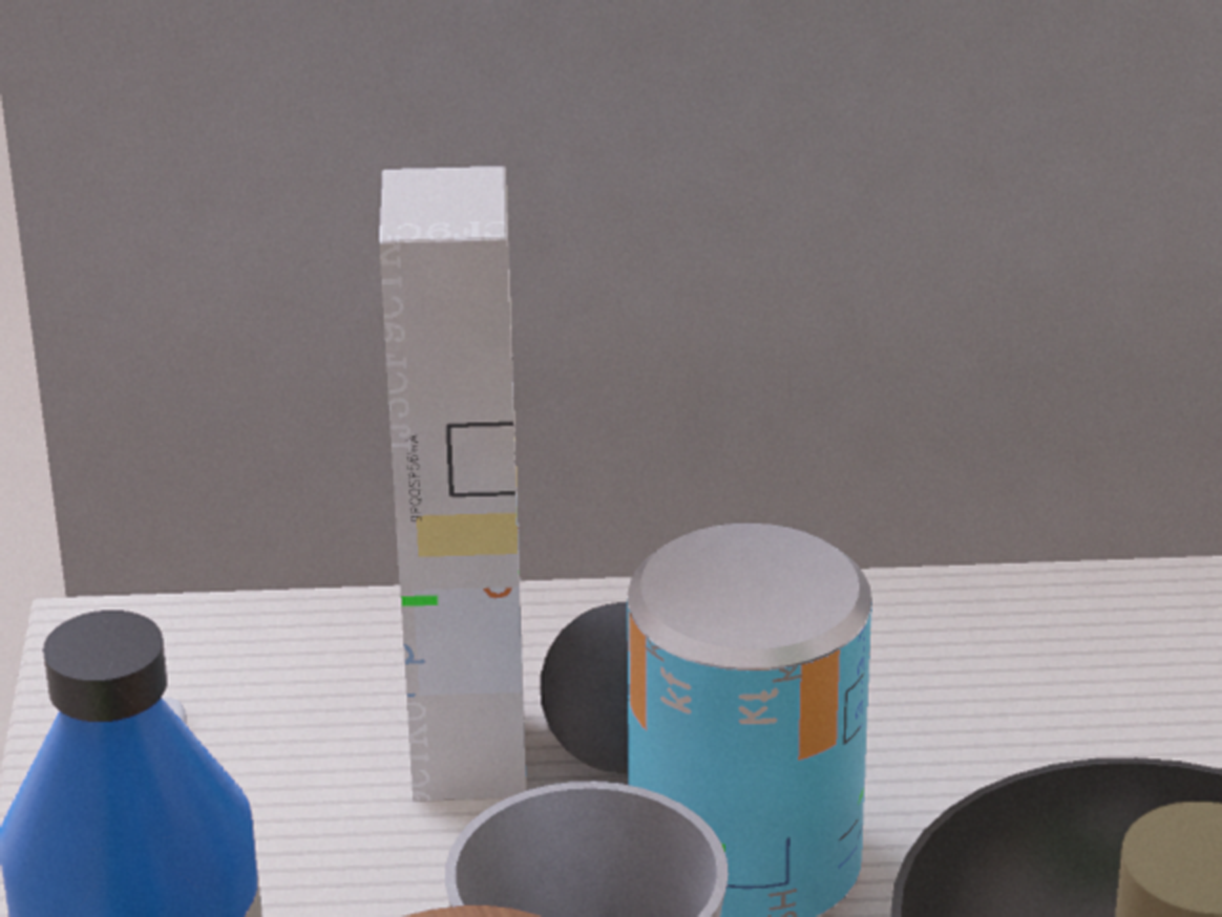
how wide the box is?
I'd put it at 38 mm.
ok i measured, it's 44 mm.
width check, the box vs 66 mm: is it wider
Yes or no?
No.
